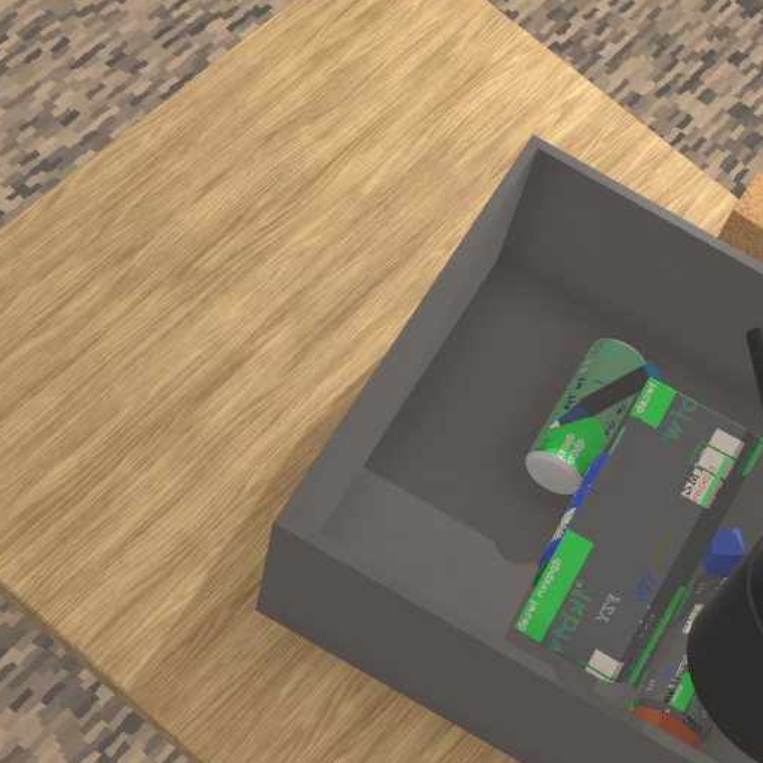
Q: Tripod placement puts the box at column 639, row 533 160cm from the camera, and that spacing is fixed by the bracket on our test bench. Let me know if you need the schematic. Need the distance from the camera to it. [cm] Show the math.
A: Depth ~ 160.0 cm (your figure)
There's nothing to calculate: the depth is 160.0 cm.
